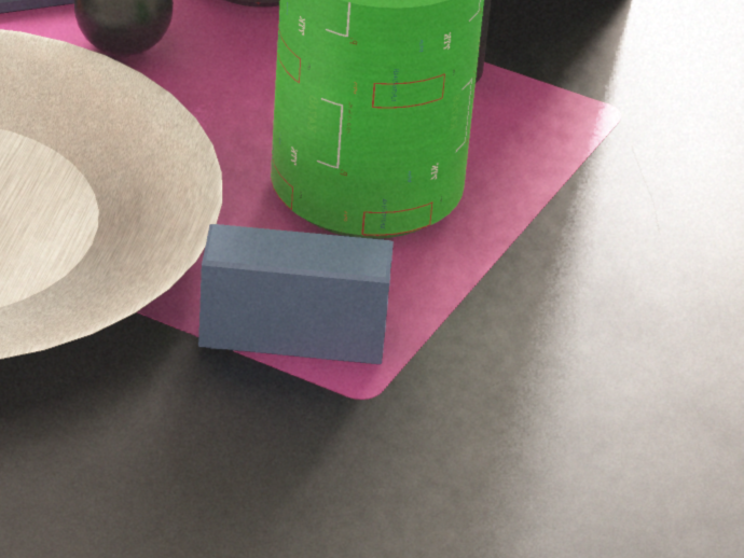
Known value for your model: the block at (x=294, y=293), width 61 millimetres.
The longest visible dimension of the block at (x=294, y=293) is 91 millimetres.
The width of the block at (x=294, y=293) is 61 millimetres.
